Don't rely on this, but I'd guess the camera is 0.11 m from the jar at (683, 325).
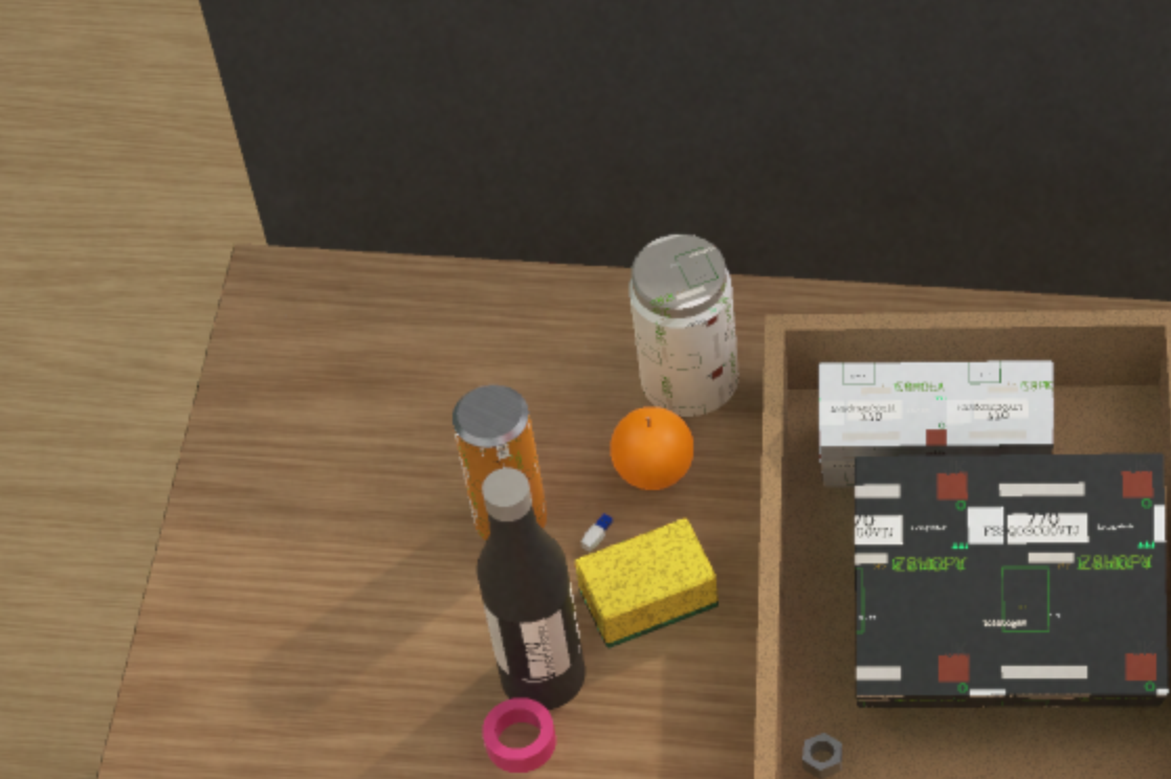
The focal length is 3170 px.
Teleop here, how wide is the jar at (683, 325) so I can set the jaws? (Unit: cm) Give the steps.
Depth ≈ 225.5 cm
Edge pixels: (636, 331), (734, 319)
Span in pixels = √((734 - 636)² + (331 - 319)²) = 99 px
Actual span = depth × span in pixels / focal length = 225.5 × 99 / 3170 = 7.0 cm
